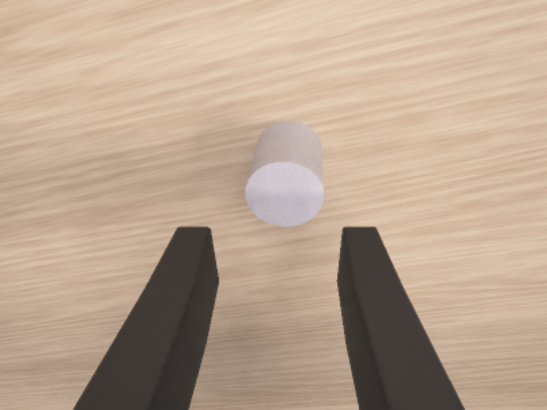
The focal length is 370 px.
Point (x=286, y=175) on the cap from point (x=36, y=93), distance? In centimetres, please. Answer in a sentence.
In the real scene, point (x=286, y=175) on the cap and point (x=36, y=93) are separated by 8.6 cm, point to point.
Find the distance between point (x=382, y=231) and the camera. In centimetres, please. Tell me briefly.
Along the camera's viewing axis, point (x=382, y=231) is 14.4 cm out.
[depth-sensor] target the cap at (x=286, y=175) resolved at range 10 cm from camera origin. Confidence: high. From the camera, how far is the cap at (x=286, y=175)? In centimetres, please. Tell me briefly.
The depth at the cap at (x=286, y=175) is 10 cm.
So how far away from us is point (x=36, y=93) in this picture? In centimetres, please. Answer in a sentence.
Seen from the camera, point (x=36, y=93) lies at a depth of 12.1 cm.
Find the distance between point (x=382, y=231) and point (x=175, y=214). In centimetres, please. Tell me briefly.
The straight-line distance between point (x=382, y=231) and point (x=175, y=214) is 8 cm.
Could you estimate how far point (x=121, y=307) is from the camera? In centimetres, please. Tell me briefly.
In camera coordinates, point (x=121, y=307) has a depth of 18.4 cm.
